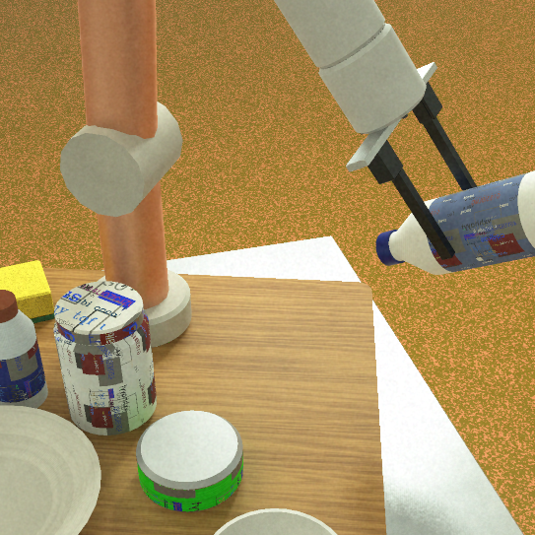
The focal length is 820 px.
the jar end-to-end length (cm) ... 13
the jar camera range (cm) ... 64.5
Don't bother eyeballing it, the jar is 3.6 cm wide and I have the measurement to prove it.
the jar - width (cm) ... 3.6
